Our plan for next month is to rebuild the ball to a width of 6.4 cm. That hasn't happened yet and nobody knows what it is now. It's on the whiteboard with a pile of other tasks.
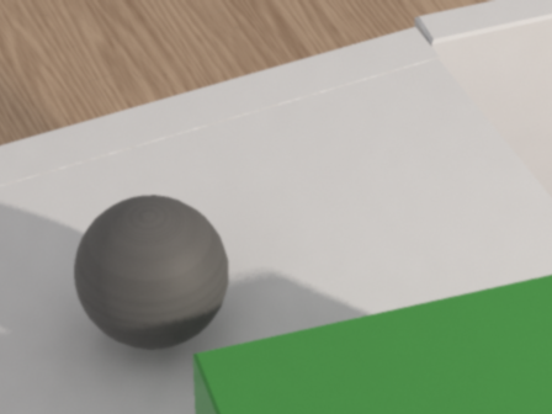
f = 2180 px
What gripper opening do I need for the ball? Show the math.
Distance from the camera ≈ 55.5 cm
Opposite edges: (74, 272), (227, 272)
Size in pixels = 227 - 74 = 153 px
Actual size = distance from the camera * size in pixels / focal length = 55.5 * 153 / 2180 = 3.9 cm
